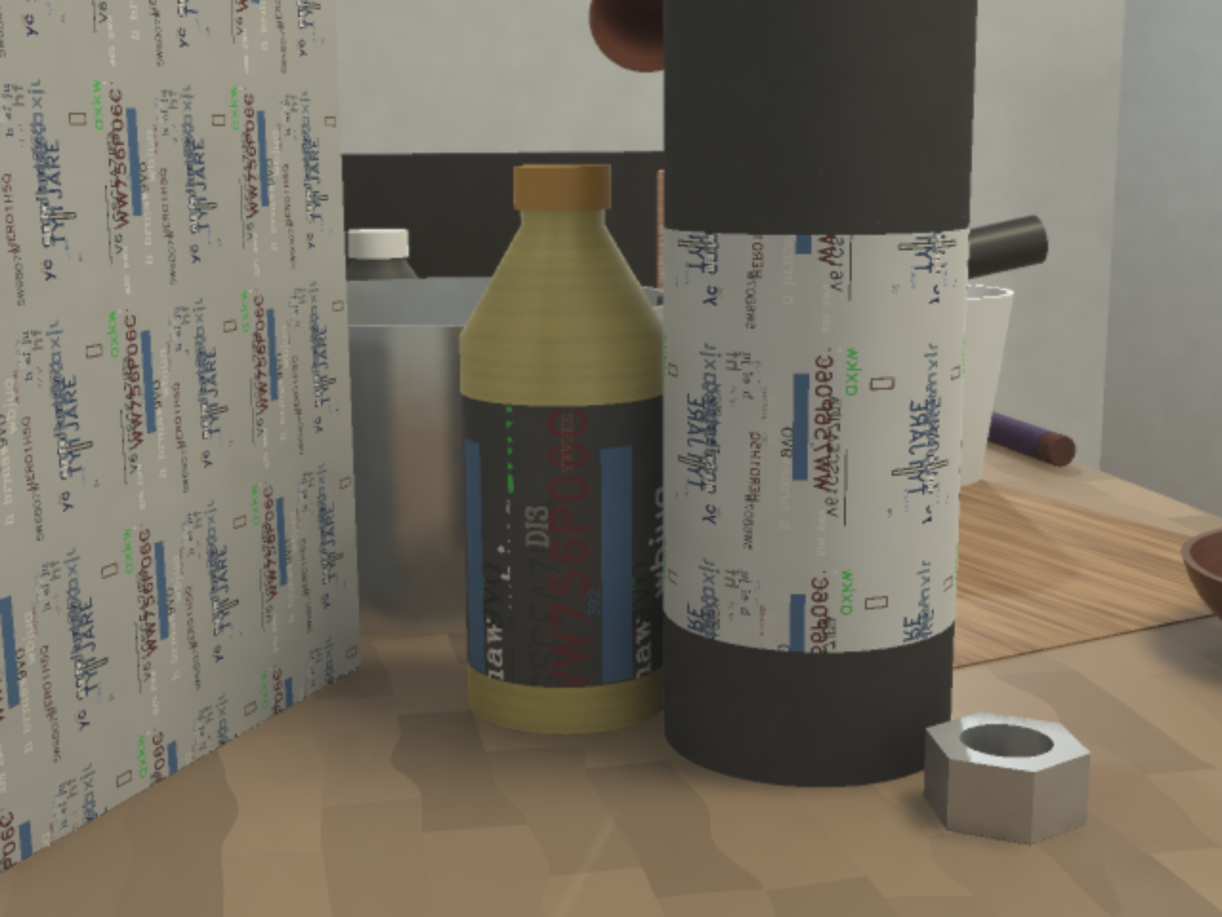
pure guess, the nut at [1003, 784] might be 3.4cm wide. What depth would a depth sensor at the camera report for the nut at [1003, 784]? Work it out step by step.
Physical size ≈ 4.2 cm
Edges: (925, 771), (1086, 785)
Apparent size = √((1086 − 925)² + (785 − 771)²) = 162 px
Focal length ≈ 1610 px
Distance from the camera = focal length × physical size ÷ apparent size = 1610 × 4.2 ÷ 162 = 41.7 cm
